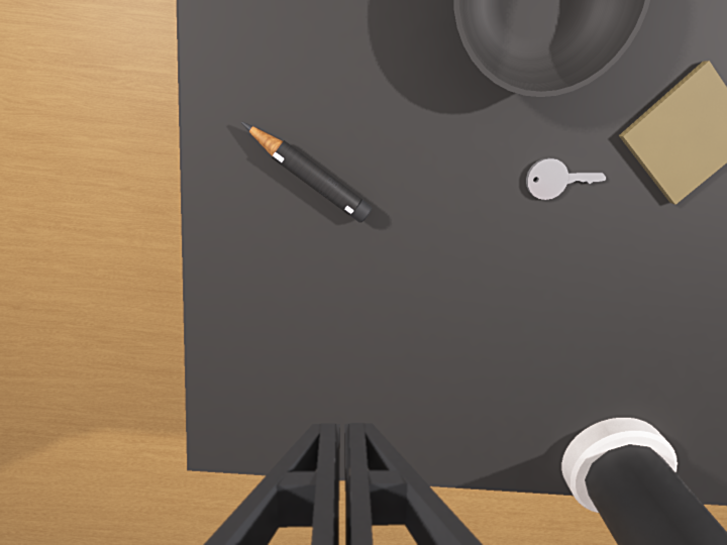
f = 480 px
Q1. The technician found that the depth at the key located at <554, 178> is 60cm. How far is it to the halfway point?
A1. 30cm

